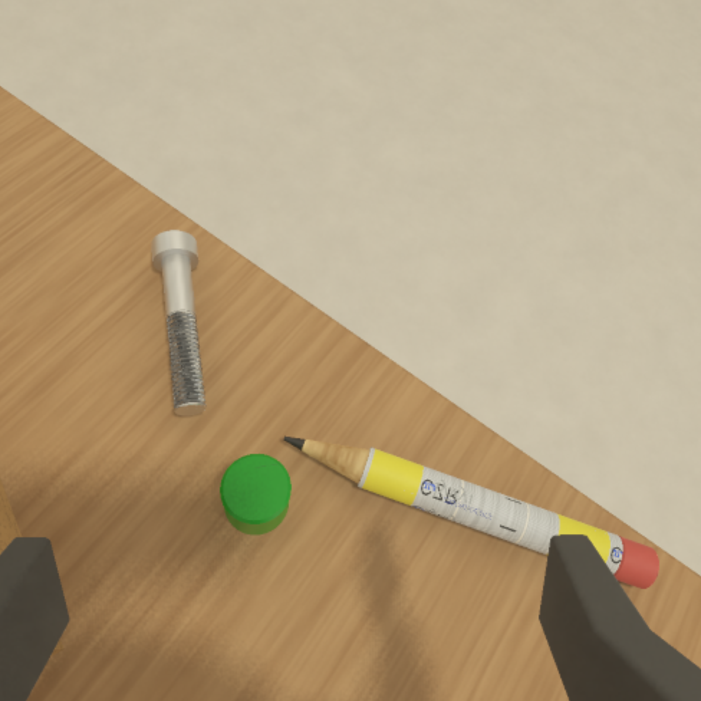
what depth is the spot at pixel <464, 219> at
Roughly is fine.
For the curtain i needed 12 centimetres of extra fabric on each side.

Around 124 centimetres.

